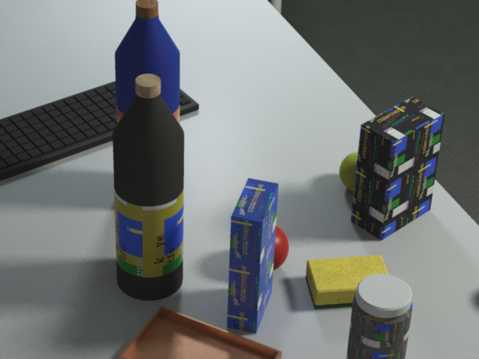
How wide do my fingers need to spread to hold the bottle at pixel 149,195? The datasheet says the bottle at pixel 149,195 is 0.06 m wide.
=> 0.06 m wide.
